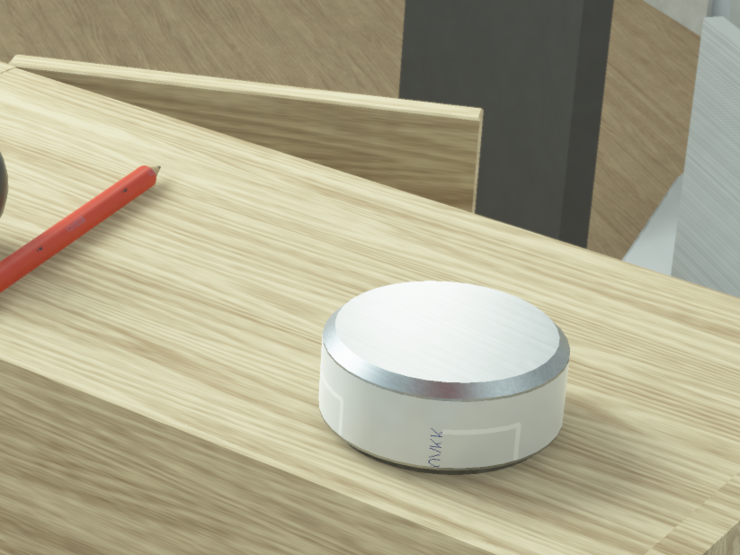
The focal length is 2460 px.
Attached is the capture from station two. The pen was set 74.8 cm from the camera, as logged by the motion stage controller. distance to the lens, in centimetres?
74.8
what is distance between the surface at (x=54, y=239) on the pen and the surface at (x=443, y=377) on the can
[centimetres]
16.5
